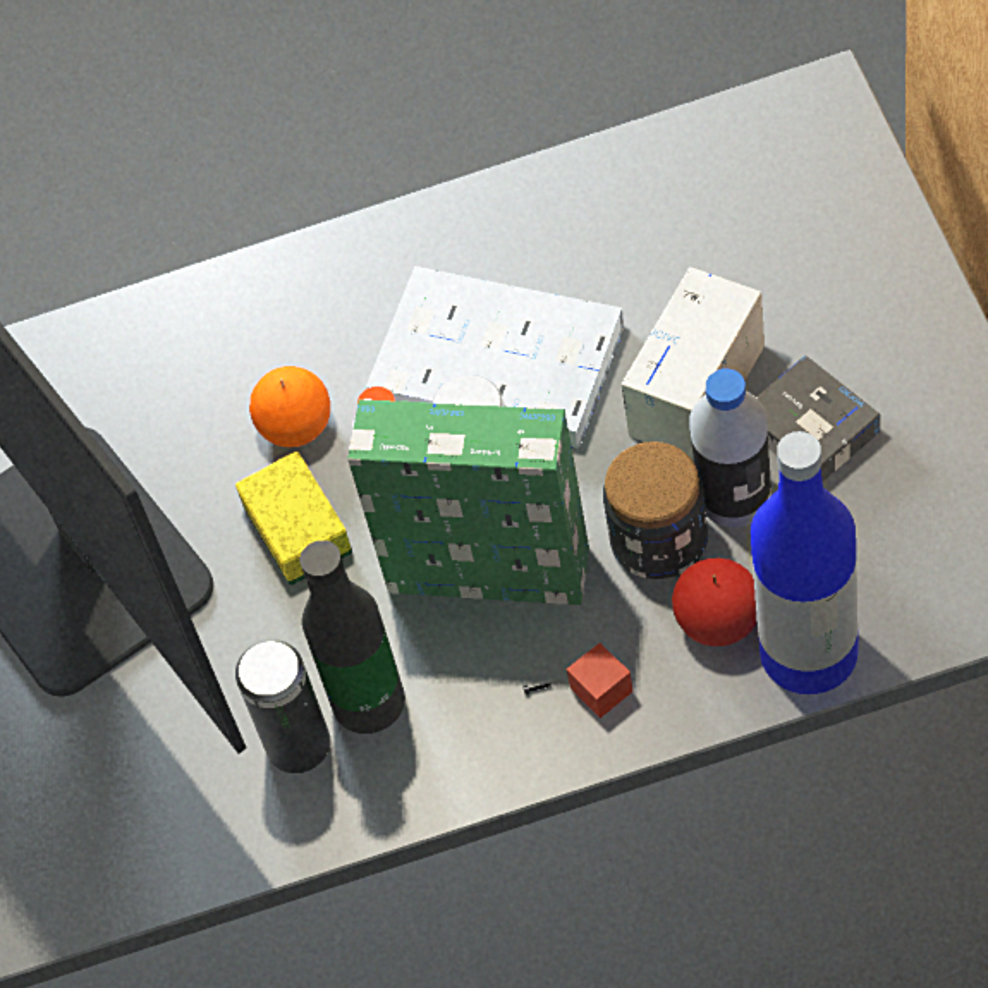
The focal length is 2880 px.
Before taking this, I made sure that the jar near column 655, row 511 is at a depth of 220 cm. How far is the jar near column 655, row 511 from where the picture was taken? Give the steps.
Depth: about 220.0 cm (as stated)
No estimate is needed, so the answer is 220.0 cm.
